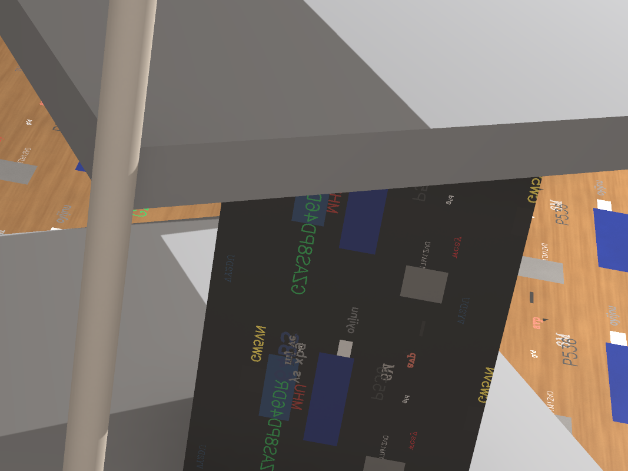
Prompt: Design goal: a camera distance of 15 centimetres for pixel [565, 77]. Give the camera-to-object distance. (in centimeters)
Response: Its depth is about 46.9 centimetres.

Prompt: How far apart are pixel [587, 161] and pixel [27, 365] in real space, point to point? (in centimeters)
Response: Close to 26.1 centimetres.

